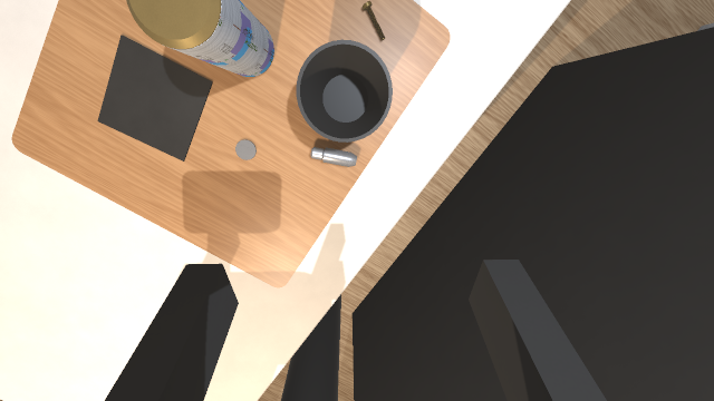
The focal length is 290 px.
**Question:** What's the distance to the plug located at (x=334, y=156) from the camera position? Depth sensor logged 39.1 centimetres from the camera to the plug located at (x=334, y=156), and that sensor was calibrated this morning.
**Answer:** Depth: 39.1 centimetres.

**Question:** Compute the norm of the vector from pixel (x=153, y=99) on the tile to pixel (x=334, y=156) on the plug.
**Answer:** I get 25 centimetres.

